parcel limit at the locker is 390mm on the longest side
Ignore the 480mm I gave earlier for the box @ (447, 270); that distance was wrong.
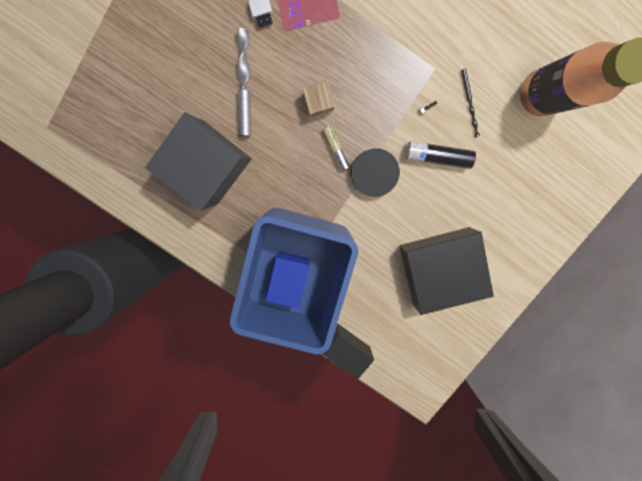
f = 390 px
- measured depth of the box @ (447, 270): 376mm
